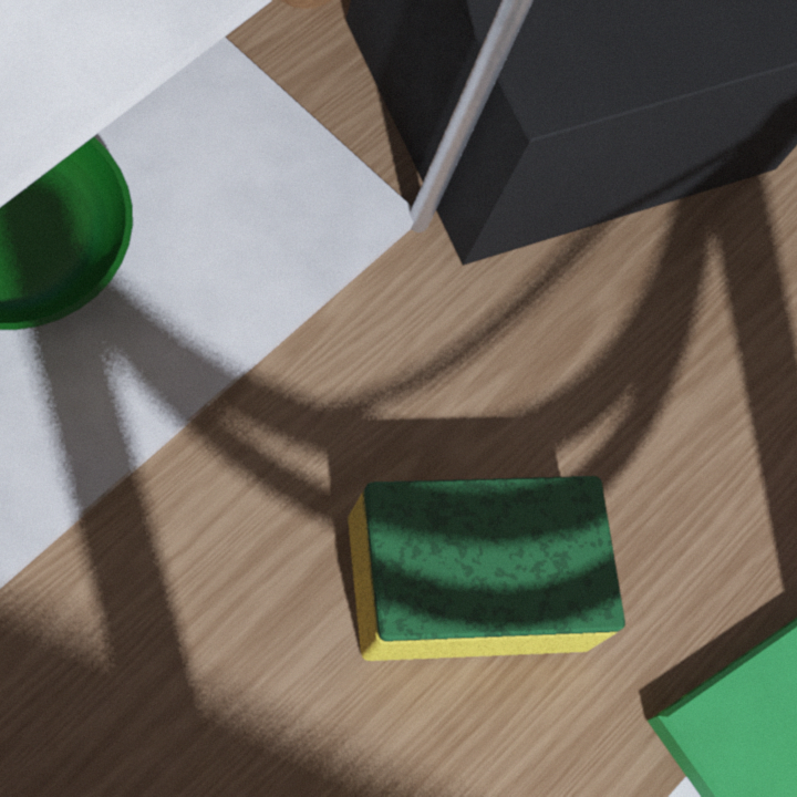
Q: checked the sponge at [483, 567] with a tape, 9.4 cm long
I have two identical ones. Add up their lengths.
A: 18.8 cm
